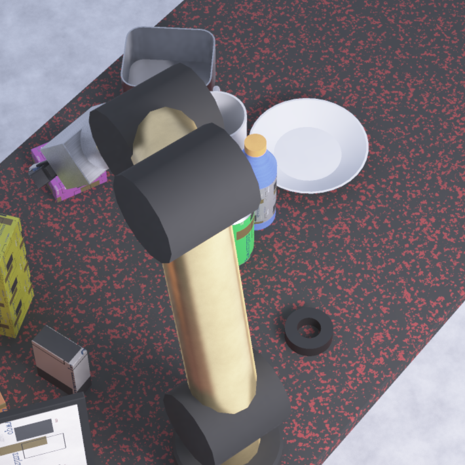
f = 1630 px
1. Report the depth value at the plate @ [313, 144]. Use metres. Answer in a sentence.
The z-distance from the camera to the plate @ [313, 144] is 2.4m.
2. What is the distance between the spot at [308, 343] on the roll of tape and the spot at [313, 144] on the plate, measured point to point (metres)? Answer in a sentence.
Measured point to point, the spot at [308, 343] on the roll of tape and the spot at [313, 144] on the plate are 0.3m apart.
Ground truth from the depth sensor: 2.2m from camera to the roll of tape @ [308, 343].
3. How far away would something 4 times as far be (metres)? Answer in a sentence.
That comes to 8.8m.
